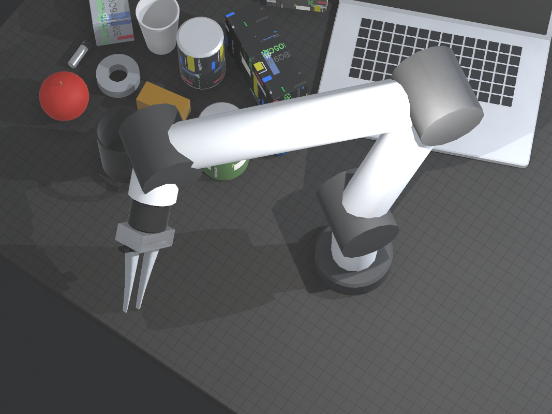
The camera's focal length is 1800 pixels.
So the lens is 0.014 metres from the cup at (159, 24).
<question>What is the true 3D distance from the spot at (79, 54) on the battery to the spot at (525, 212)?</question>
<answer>0.76 metres</answer>
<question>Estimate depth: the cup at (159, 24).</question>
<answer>0.014 metres can't be right. It looks like about 2.93 metres.</answer>
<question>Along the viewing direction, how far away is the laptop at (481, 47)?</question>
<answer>2.91 metres</answer>
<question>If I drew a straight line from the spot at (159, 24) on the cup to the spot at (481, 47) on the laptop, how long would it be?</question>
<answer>0.52 metres</answer>
